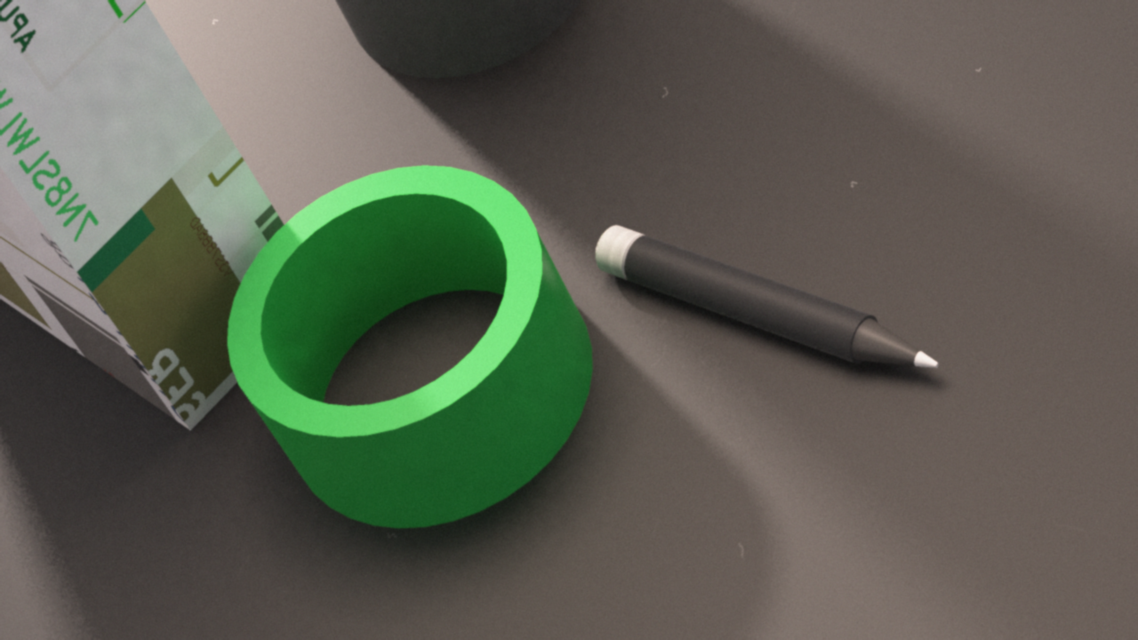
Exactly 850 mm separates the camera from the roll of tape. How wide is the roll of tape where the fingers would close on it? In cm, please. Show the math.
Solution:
Distance from the camera ~ 85.0 cm (given)
Endpoints: (266, 424), (557, 271)
Size in pixels = sqrt((557 - 266)**2 + (424 - 271)**2) = 329 px
Focal length ~ 2990 px
Actual size = distance from the camera * size in pixels / focal length = 85.0 * 329 / 2990 = 9.4 cm
